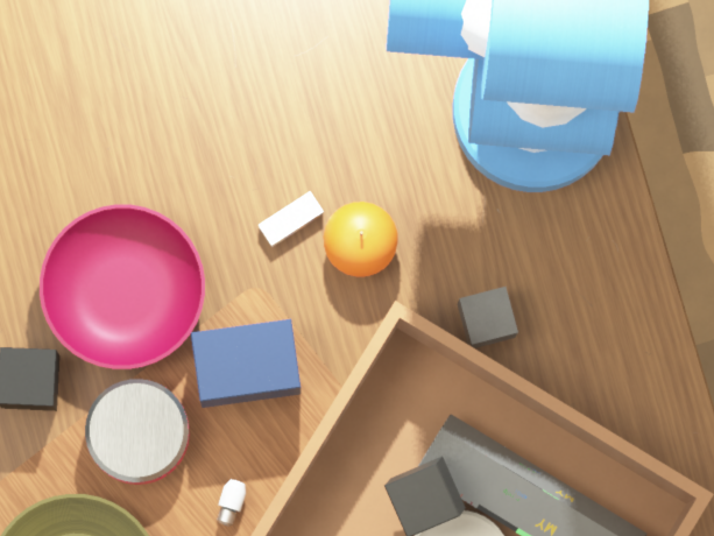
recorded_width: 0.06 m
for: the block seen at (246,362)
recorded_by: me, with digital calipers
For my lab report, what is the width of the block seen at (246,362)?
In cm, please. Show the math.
Real size = 6.0 cm, as given
Answer: 6.0 cm
